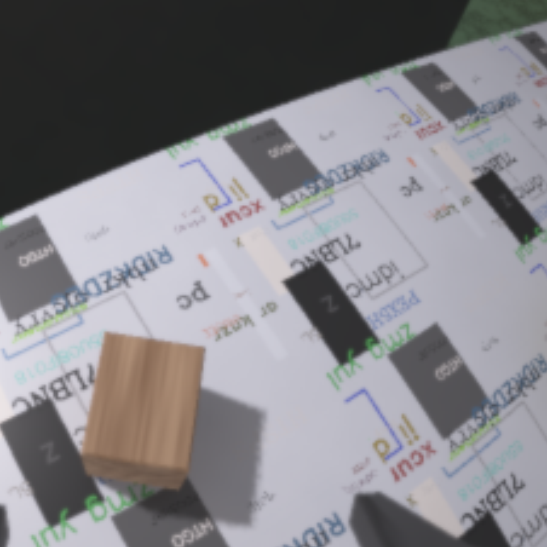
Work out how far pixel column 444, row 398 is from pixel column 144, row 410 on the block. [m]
0.165 metres.

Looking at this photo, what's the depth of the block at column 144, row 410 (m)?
0.224 metres.

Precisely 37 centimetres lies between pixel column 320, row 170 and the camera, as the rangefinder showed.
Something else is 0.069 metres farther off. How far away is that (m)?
0.439 metres.

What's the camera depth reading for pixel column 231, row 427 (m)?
0.28 metres.

